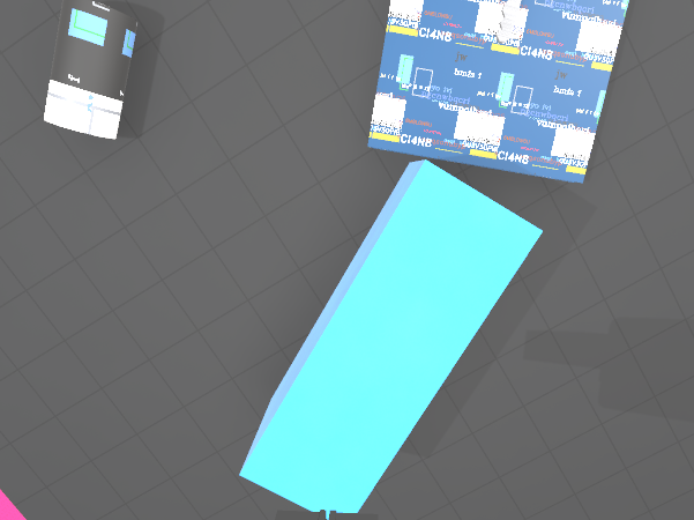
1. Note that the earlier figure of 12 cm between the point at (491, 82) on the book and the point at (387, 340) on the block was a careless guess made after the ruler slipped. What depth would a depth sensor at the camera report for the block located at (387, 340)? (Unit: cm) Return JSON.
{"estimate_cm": 21.4}
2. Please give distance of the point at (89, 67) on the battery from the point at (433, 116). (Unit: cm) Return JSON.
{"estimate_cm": 17.2}
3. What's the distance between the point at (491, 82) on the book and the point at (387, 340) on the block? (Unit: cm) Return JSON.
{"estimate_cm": 14.7}
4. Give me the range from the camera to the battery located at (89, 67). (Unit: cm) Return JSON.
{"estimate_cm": 24.5}
